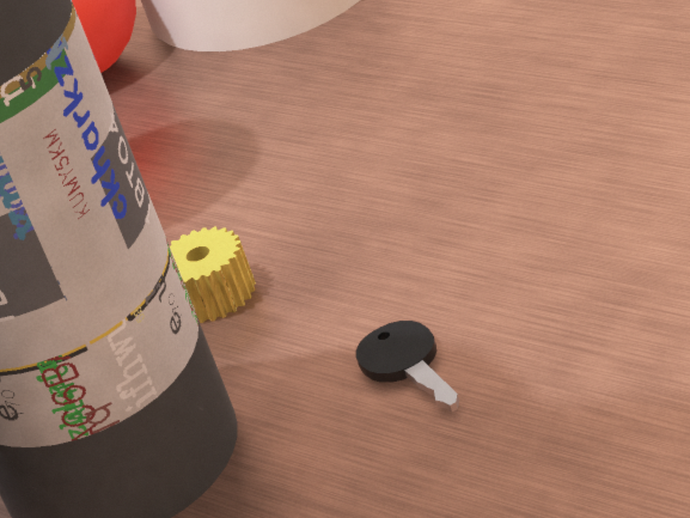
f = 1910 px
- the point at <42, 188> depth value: 20 inches
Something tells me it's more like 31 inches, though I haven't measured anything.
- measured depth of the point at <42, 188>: 20 inches
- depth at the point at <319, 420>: 23 inches
